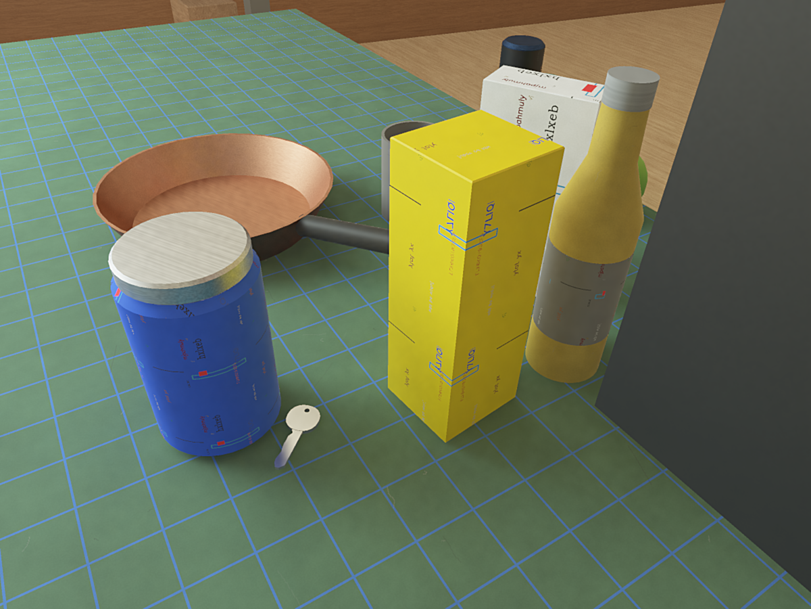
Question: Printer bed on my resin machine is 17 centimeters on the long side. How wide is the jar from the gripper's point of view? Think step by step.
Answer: Distance from the camera ≈ 37.6 cm
Endpoints: (133, 356), (267, 309)
Apparent size = sqrt((267 - 133)^2 + (356 - 309)^2) = 142 px
Focal length ≈ 610 px
Actual size = distance from the camera * apparent size / focal length = 37.6 * 142 / 610 = 8.8 cm
